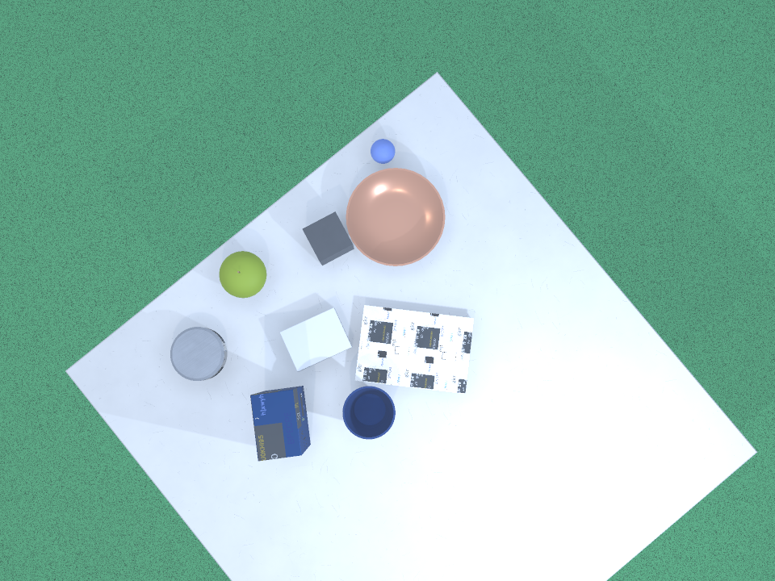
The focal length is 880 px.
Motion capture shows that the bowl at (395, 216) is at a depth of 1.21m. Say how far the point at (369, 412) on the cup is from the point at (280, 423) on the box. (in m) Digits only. 0.17
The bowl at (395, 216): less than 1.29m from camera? yes
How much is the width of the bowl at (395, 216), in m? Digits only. 0.13
